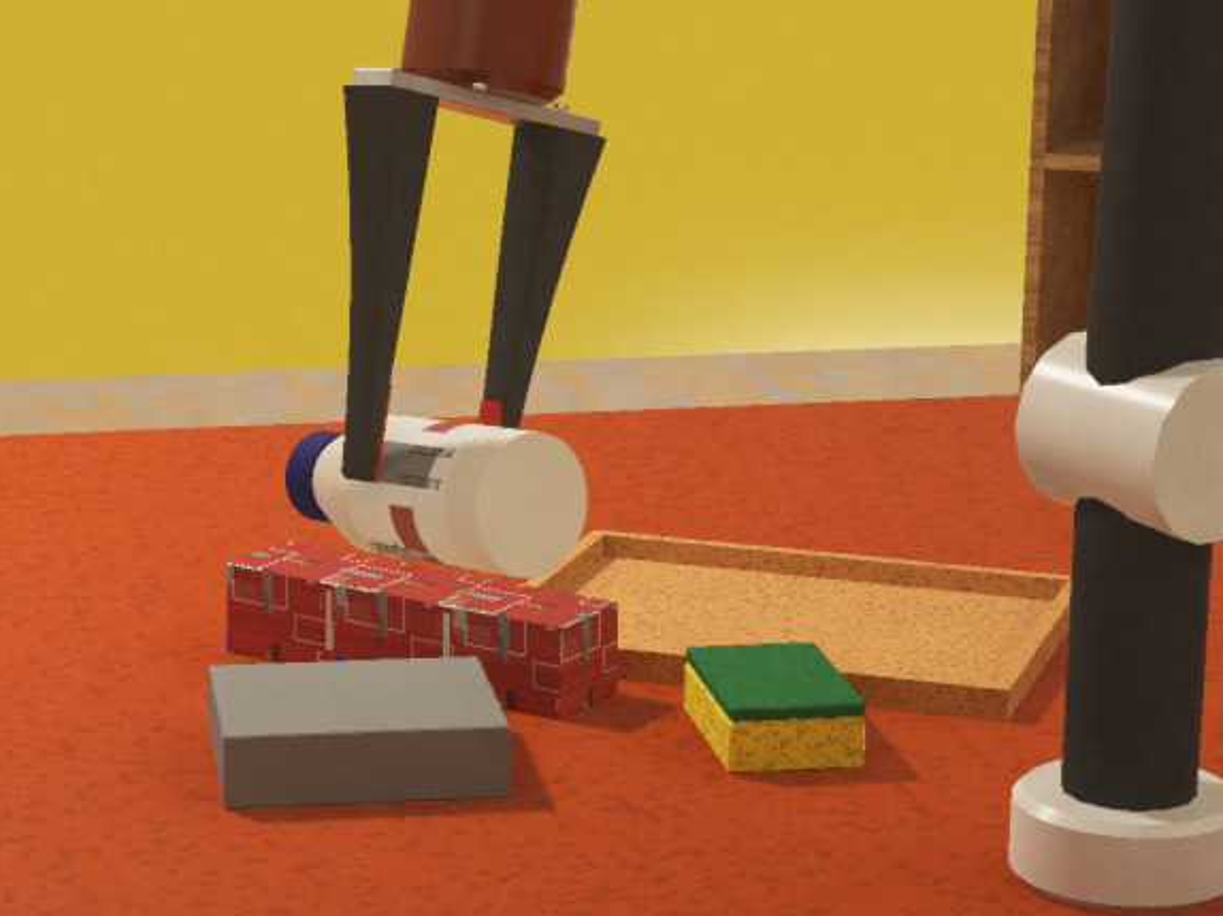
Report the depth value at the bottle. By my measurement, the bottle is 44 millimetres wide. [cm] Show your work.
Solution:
Actual size: about 4.4 cm (as stated)
Edges: (427, 561), (444, 421)
Size in pixels = sqrt((444 - 427)^2 + (561 - 421)^2) = 141 px
Focal length: about 3470 px
Distance = focal length * actual size / size in pixels = 3470 * 4.4 / 141 = 108.3 cm
